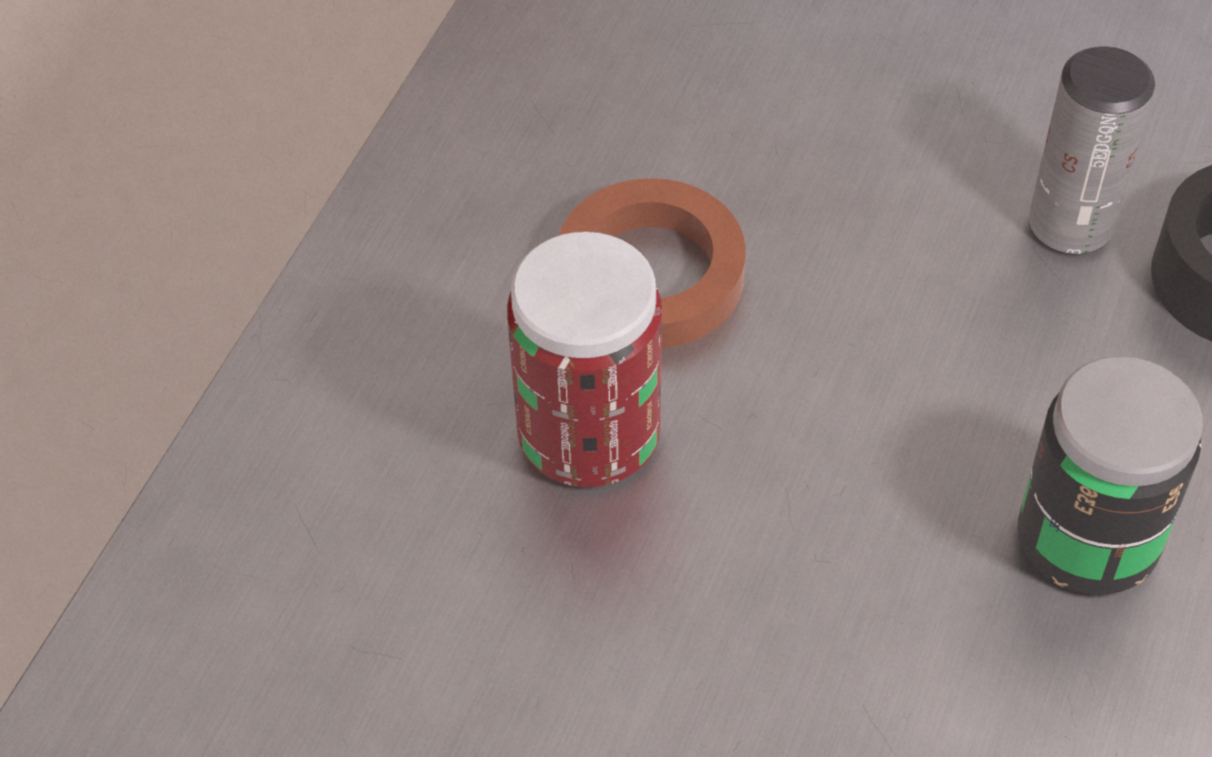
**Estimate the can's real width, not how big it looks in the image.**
For the can, the width is 5.1 centimetres.

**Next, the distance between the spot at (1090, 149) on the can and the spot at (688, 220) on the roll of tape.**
In the real scene, the spot at (1090, 149) on the can and the spot at (688, 220) on the roll of tape are separated by 24.6 centimetres, point to point.

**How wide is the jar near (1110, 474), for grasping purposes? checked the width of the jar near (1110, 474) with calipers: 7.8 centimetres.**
The true width of the jar near (1110, 474) is 7.8 centimetres.

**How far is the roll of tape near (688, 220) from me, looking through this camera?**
In camera coordinates, the roll of tape near (688, 220) has a depth of 127.6 centimetres.

